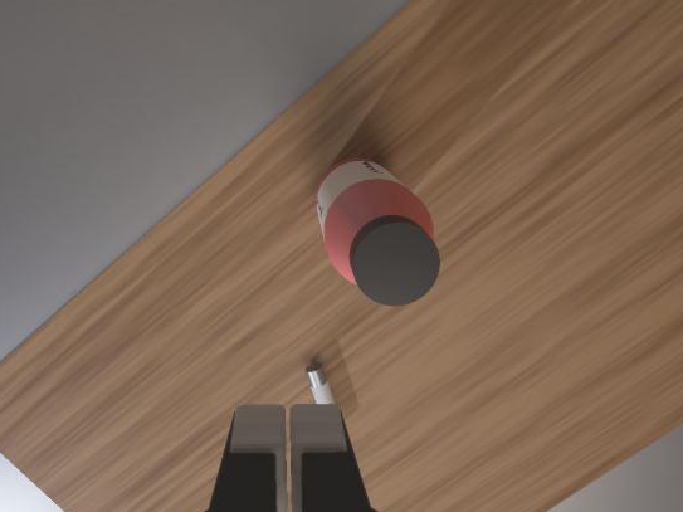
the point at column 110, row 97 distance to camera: 33 cm.
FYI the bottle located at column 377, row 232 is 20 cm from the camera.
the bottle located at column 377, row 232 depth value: 20 cm.
